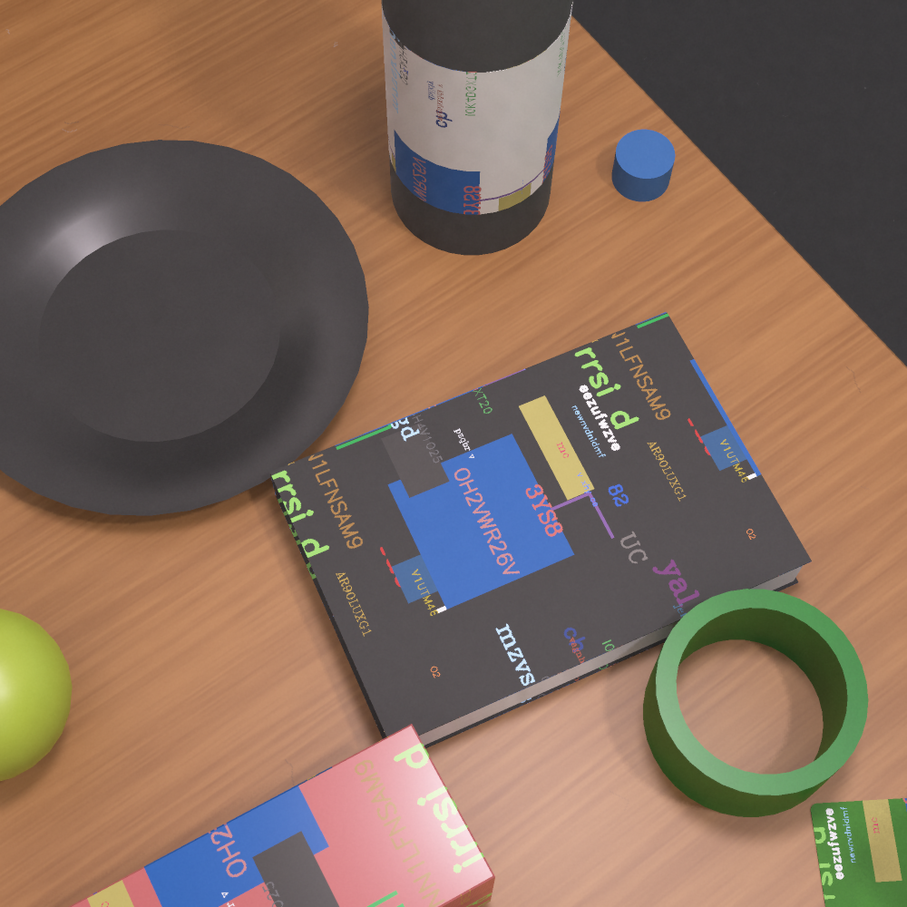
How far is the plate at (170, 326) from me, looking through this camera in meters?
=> 0.809 meters
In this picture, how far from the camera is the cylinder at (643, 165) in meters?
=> 0.832 meters
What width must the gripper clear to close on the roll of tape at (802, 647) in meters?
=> 0.104 meters
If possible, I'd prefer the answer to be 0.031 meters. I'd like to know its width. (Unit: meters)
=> 0.104 meters
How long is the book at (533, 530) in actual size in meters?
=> 0.218 meters
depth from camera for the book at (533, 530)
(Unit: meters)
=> 0.735 meters
